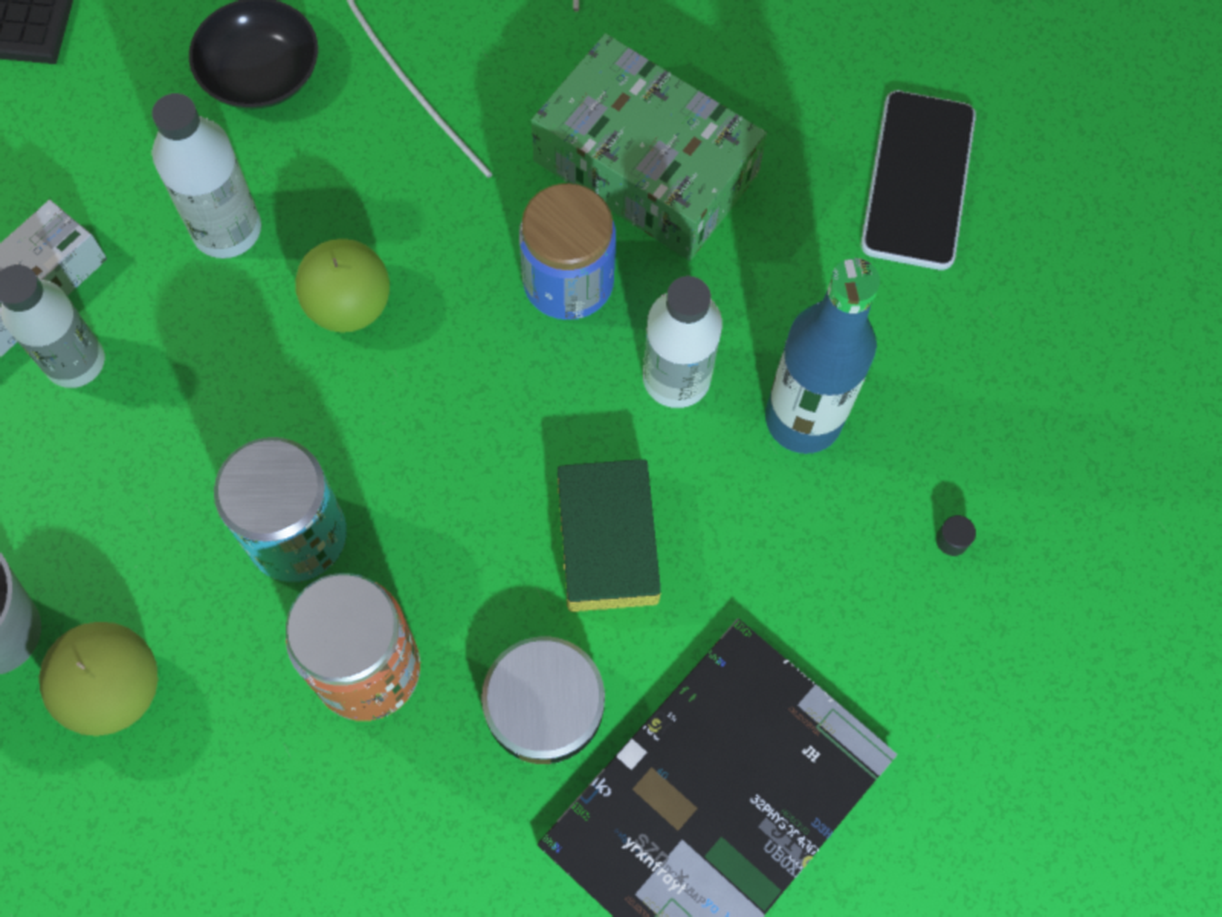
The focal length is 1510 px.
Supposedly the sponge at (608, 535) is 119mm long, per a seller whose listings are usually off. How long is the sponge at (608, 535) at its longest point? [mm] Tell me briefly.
Along its longest axis, the sponge at (608, 535) measures 108mm.
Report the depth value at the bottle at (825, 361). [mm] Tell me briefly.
The bottle at (825, 361) has a depth from the camera of 1001mm.
